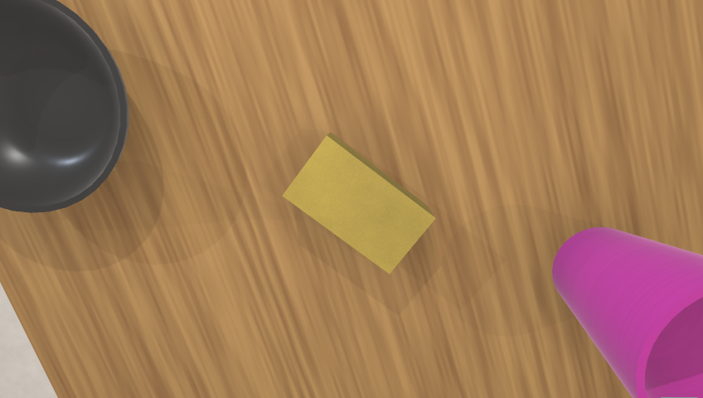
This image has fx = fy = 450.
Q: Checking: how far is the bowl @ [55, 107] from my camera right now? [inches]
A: 9 inches
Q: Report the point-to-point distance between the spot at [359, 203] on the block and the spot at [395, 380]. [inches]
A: 4.6 inches
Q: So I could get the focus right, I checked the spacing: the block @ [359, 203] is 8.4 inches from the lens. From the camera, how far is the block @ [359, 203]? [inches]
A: 8.4 inches
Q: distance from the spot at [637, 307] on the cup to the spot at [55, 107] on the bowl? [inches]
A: 10.9 inches
